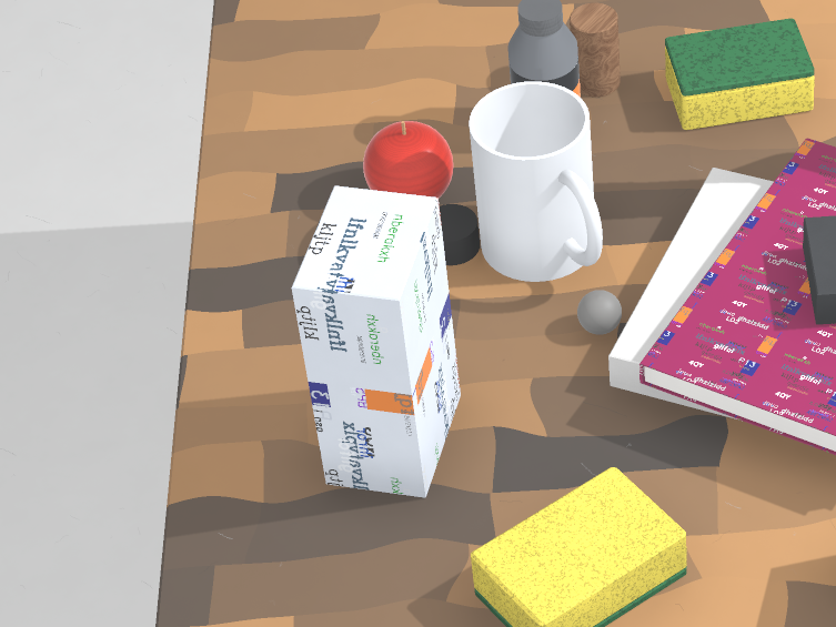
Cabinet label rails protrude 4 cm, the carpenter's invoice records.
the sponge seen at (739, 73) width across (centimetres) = 7
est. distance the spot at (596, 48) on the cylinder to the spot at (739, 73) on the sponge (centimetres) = 10
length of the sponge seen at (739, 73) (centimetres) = 10
